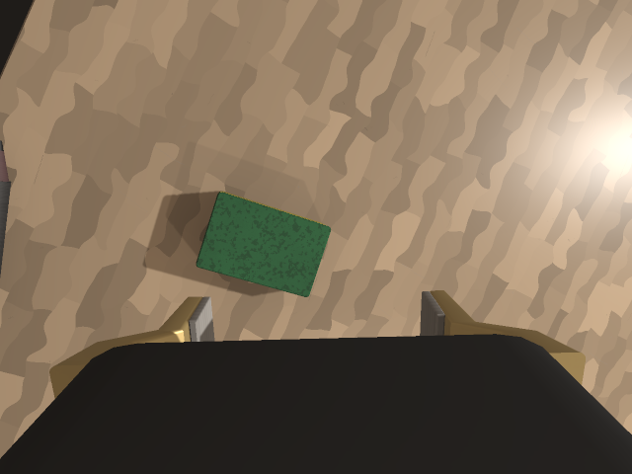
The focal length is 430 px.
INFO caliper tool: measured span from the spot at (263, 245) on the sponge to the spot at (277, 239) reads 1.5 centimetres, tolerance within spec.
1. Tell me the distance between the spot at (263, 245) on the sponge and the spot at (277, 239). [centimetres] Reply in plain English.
It's 1.5cm, as stated.
